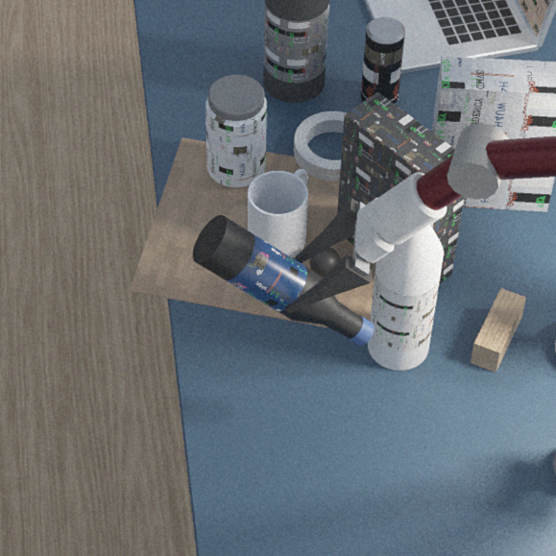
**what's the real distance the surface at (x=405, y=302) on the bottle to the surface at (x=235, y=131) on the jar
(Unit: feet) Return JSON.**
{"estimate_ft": 1.2}

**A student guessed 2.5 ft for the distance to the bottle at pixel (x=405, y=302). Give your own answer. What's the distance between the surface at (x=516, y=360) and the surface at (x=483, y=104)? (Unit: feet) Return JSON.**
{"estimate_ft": 1.1}

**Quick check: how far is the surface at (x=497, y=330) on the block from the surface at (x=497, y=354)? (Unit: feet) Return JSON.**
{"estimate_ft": 0.1}

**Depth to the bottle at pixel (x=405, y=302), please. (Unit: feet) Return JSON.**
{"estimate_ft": 6.4}

